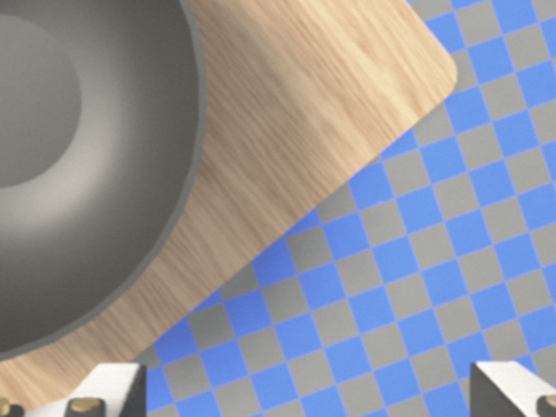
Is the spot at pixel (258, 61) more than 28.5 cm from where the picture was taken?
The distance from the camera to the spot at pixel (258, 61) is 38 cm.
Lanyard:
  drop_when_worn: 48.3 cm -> yes
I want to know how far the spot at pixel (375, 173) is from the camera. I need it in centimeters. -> 39.7
